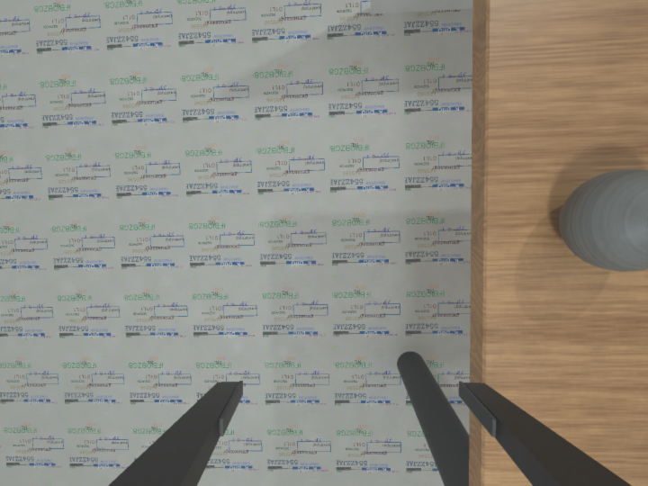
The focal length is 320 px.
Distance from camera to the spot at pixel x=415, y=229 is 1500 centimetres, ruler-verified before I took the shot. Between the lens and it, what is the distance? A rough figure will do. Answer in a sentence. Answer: Roughly 105 centimetres. The 1500 centimetres figure must have the wrong number or unit.
